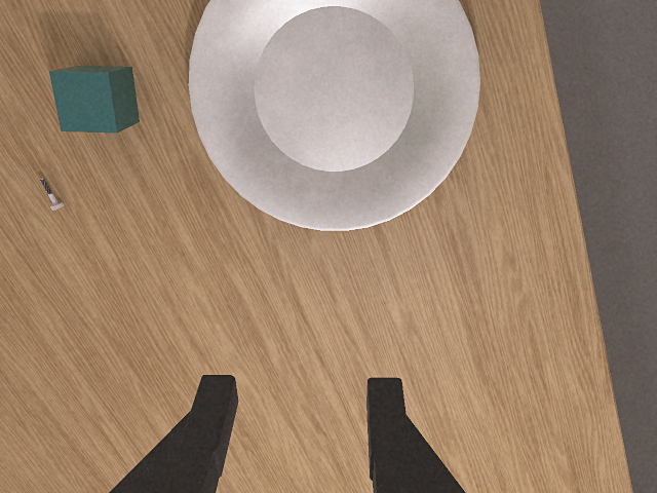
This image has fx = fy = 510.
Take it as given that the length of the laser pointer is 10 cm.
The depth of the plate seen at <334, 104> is 37.5 cm.
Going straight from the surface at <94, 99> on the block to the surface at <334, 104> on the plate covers 16.4 cm.
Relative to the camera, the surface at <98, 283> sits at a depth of 45.4 cm.
